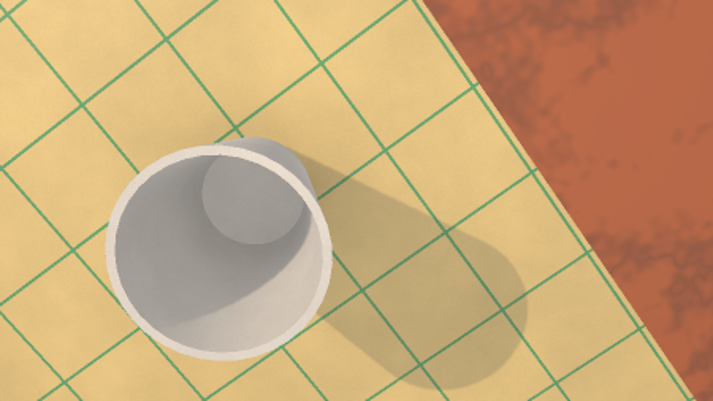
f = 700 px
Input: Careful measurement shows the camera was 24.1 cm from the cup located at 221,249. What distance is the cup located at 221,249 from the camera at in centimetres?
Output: 24.1 cm.
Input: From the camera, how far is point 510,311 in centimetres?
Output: 26.3 cm.
